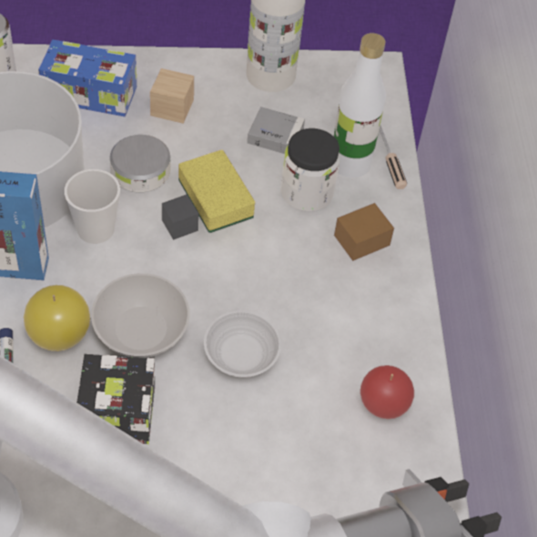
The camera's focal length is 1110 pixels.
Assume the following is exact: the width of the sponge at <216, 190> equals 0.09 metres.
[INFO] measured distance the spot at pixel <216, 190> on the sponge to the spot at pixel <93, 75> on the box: 0.31 metres
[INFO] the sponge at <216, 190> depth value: 1.81 metres
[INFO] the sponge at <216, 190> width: 0.09 metres
